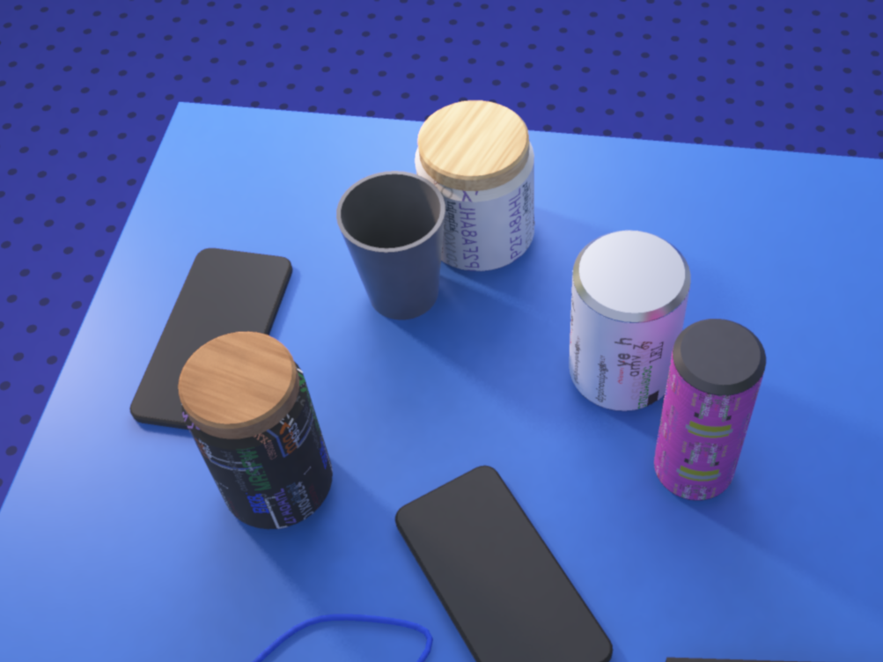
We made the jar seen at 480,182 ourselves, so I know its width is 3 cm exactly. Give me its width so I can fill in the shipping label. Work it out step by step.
Actual size = 3.0 cm (as stated)
There's nothing to calculate: the width is 3.0 cm.
